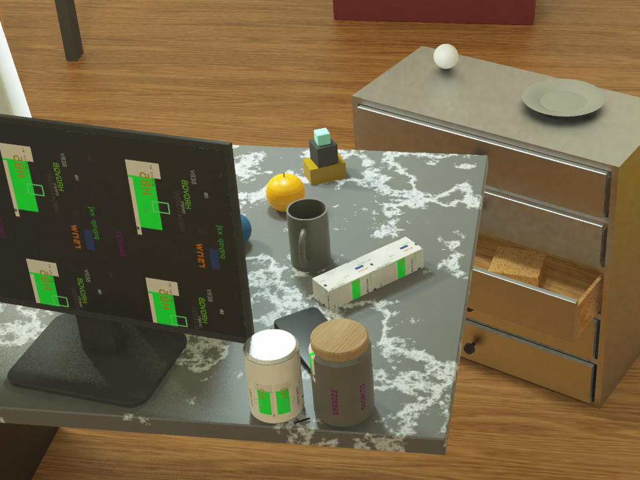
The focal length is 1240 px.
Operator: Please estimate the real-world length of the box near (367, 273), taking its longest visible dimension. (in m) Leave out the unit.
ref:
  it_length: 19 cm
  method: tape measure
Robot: 0.19
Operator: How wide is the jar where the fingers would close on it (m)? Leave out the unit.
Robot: 0.08
